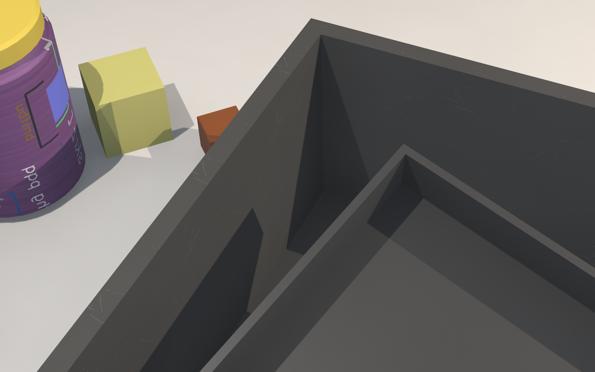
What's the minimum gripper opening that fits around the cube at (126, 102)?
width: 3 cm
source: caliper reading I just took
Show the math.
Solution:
True span ≈ 3.0 cm (your figure)
No estimate is needed, so the answer is 3.0 cm.
